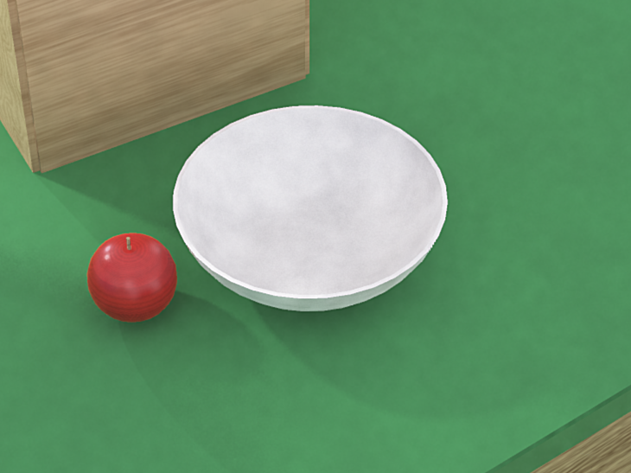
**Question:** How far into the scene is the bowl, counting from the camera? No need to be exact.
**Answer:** Roughly 1.4 m from the viewpoint.

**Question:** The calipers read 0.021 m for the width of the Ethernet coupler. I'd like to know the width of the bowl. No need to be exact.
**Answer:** About 0.2 m.

